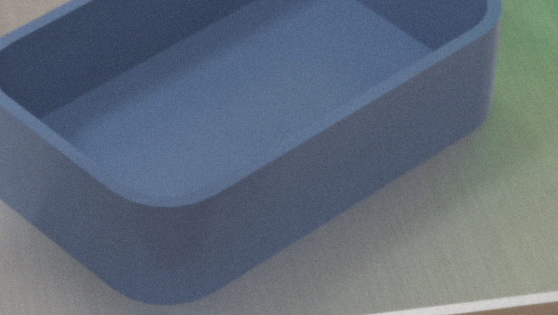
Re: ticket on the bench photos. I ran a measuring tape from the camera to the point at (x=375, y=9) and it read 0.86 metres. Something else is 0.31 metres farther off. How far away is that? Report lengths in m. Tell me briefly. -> That would be 1.17 metres.
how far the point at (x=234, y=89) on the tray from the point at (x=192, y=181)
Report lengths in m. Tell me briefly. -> I get 0.046 metres.
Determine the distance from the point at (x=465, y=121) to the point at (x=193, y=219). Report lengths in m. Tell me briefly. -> I get 0.115 metres.
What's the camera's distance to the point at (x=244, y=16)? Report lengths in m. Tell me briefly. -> 0.857 metres.
